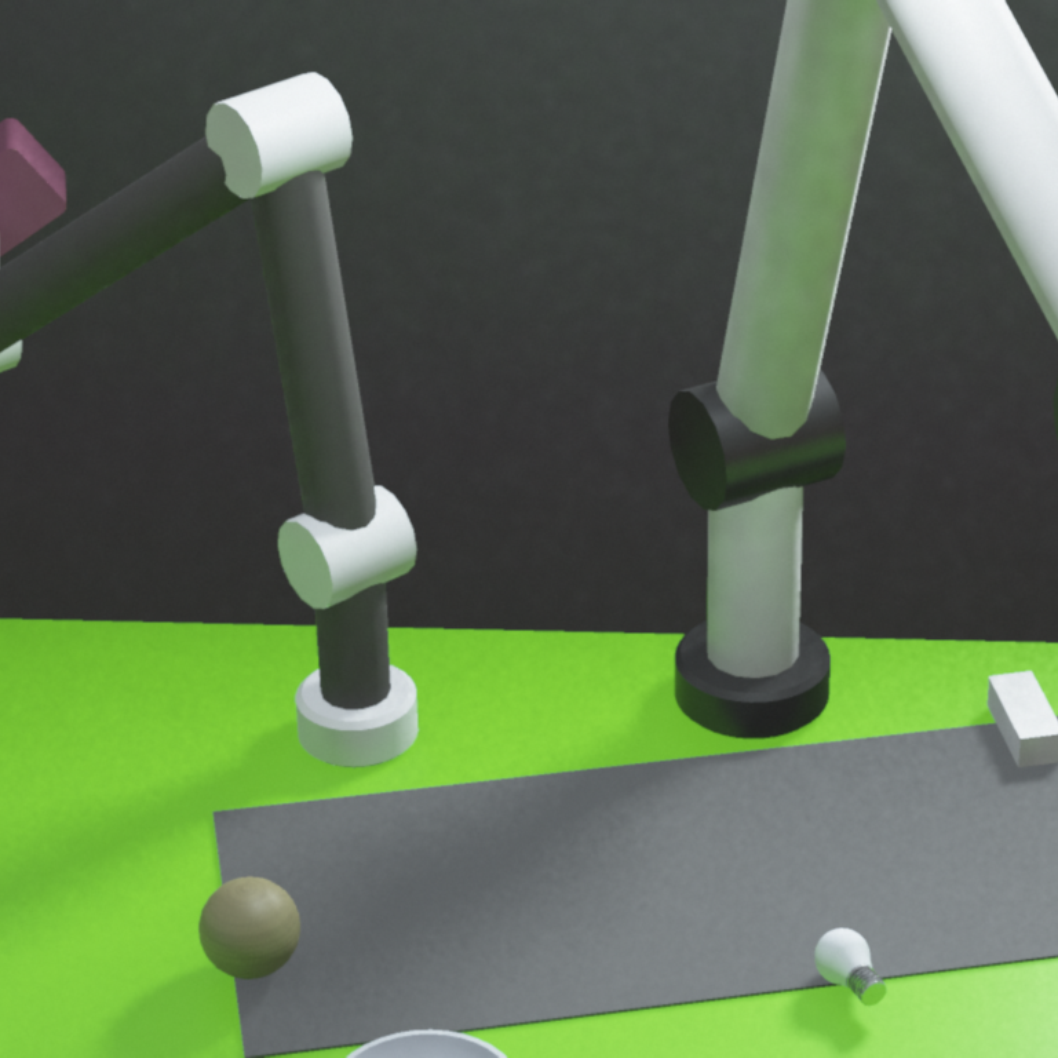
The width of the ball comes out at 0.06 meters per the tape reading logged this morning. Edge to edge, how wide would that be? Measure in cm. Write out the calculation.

Physical size ~ 6.0 cm (your figure)
There's nothing to calculate: the width is 6.0 cm.
